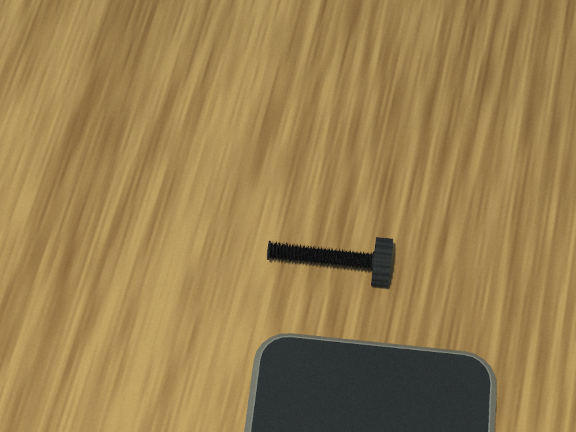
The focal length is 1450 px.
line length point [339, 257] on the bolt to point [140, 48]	4 inches
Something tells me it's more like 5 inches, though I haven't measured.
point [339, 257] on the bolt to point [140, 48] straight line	4 inches
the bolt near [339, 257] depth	17 inches
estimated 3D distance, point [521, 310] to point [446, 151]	2 inches
